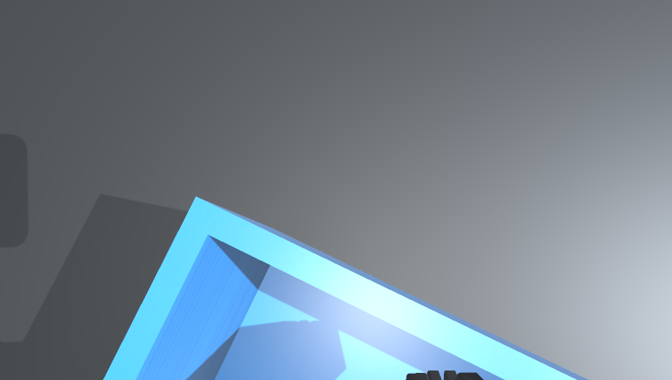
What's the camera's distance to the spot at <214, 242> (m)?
0.092

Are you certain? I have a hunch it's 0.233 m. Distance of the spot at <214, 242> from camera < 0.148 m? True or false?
true

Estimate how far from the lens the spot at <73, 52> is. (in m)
0.164

